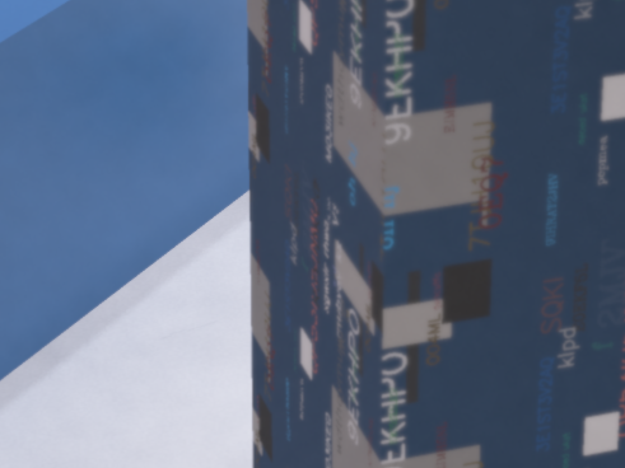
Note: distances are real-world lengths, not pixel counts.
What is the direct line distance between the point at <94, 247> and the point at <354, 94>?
8.5 inches.
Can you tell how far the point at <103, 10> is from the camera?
23.1 inches.
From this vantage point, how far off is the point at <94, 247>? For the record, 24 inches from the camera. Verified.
24 inches.
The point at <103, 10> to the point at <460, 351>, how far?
7.8 inches.
